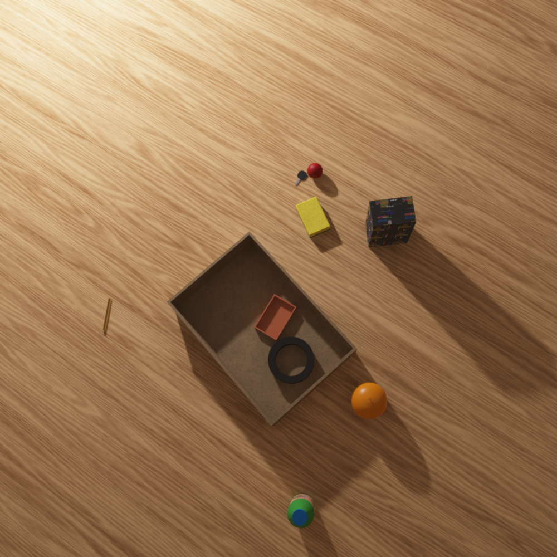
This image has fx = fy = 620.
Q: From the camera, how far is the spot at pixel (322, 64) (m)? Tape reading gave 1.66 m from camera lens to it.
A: 1.66 m
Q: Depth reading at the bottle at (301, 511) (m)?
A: about 1.23 m
